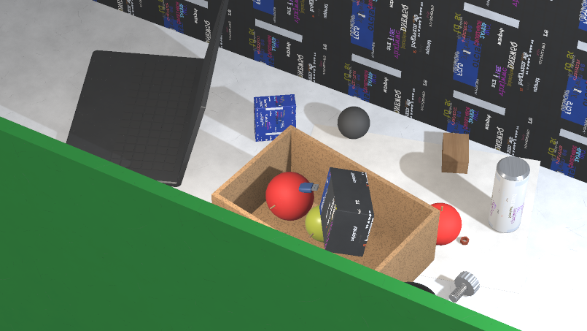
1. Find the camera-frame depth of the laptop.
About 2.64 meters
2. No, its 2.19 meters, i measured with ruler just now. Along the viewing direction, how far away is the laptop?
2.19 meters
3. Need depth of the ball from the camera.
About 2.12 meters
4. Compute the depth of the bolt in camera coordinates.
About 1.95 meters
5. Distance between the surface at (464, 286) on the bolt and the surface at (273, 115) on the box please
About 0.38 meters
